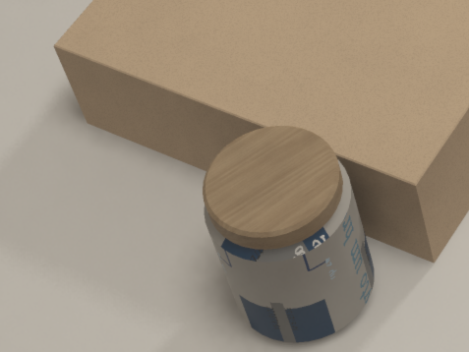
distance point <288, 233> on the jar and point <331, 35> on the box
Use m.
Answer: 0.164 meters
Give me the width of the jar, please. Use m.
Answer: 0.08 meters
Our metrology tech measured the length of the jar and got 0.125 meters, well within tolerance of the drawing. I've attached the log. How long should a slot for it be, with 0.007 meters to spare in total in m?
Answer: 0.132 meters
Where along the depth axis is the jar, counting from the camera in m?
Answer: 1 meter
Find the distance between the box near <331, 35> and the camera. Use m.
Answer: 1.125 meters
